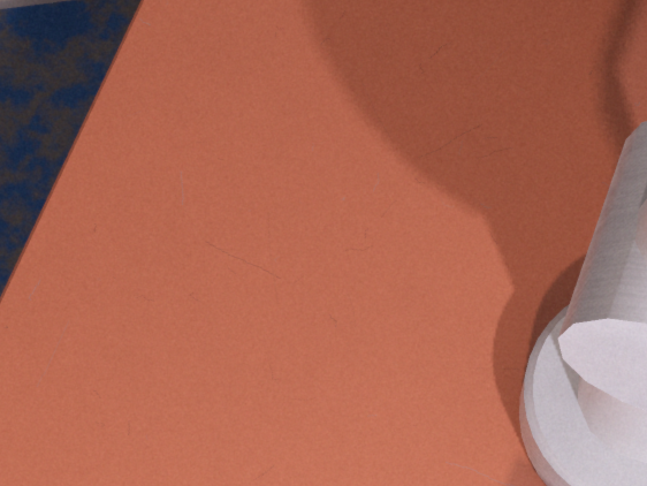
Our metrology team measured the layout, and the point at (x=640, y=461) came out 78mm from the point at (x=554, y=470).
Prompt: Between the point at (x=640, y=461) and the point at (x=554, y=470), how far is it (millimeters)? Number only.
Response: 78

